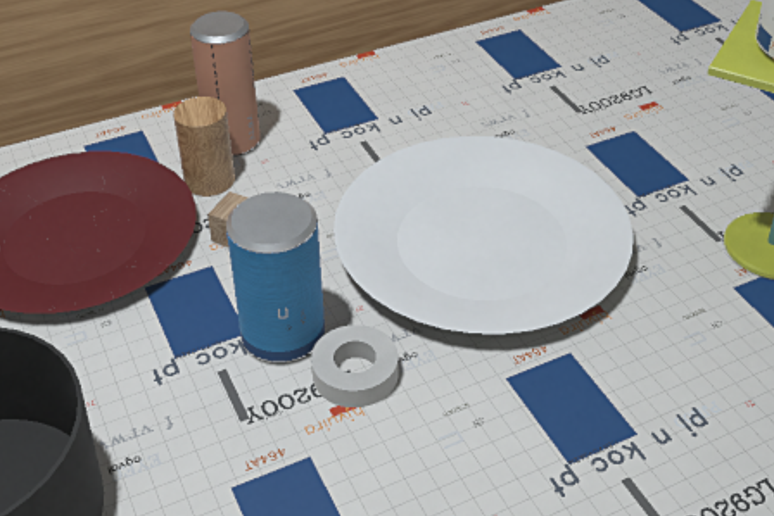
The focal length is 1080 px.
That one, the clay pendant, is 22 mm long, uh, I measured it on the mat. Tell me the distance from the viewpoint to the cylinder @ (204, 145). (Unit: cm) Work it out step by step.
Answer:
Actual size ≈ 9.2 cm
Endpoints: (197, 97), (211, 196)
Size in the image = √((211 − 197)² + (196 − 97)²) = 100 px
Depth = focal length × actual size ÷ size in the image = 1080 × 9.2 ÷ 100 = 99.4 cm
